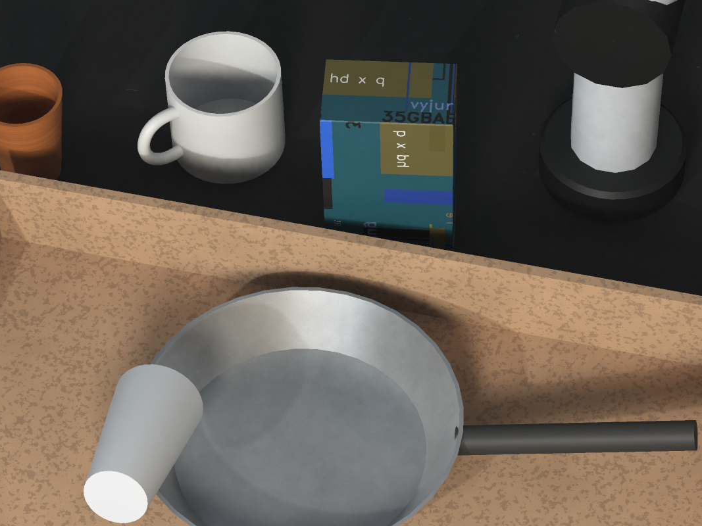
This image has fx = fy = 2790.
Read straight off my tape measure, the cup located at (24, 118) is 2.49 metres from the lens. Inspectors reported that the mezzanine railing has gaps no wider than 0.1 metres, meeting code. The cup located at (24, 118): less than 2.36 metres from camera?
Nope.
